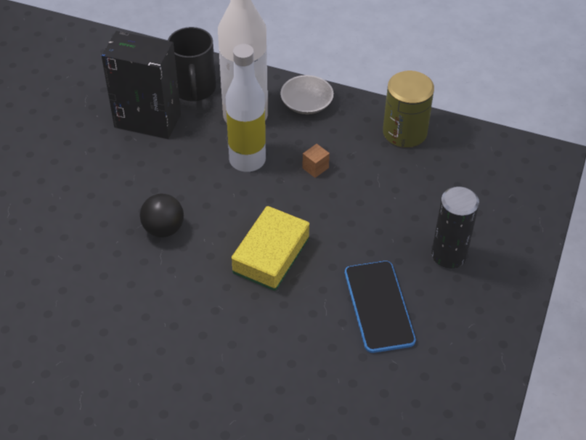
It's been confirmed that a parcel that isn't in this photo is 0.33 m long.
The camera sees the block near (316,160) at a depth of 1.64 m.
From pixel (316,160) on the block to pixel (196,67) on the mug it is 0.26 m.
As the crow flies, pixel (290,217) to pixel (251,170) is 0.15 m.
